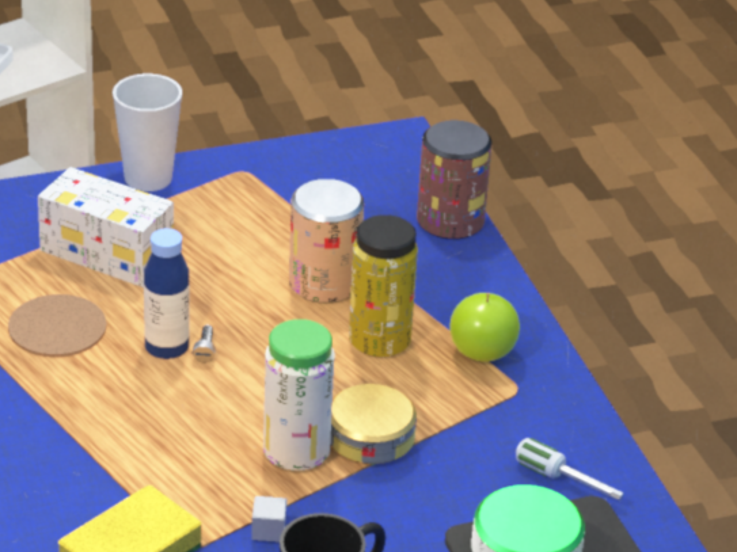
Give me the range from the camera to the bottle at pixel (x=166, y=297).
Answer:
Roughly 7.5 ft.
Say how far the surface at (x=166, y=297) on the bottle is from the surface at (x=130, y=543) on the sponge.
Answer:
I'd say 1 ft.
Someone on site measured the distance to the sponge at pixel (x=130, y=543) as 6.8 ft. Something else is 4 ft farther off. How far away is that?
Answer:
It works out to 10.8 ft.
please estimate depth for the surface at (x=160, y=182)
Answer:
8.4 ft from the camera.
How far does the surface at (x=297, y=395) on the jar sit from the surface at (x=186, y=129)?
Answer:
Straight line: 5.5 ft.
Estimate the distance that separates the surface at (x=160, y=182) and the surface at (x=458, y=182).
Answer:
1.1 ft
